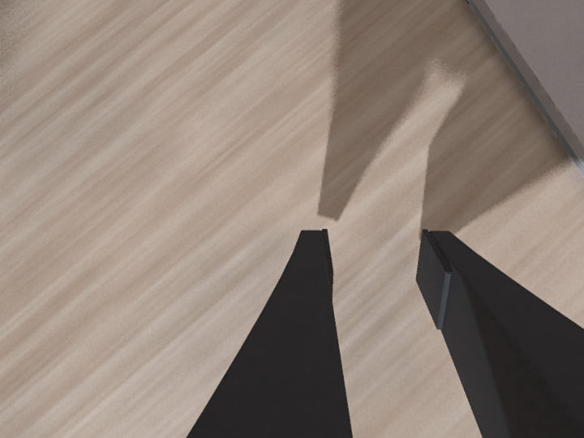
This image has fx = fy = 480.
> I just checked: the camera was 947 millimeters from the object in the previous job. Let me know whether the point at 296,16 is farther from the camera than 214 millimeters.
nope
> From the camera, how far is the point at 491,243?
It's roughly 145 millimeters from the lens.
